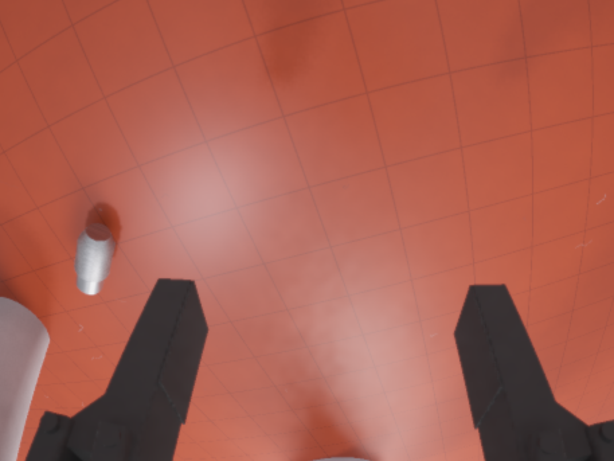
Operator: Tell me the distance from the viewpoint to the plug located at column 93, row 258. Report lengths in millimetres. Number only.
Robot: 178
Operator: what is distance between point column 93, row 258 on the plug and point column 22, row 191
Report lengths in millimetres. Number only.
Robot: 55
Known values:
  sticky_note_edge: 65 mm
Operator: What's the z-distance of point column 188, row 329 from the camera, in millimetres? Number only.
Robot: 100
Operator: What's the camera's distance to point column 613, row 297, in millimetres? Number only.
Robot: 223
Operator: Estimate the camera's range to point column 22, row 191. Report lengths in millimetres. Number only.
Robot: 178
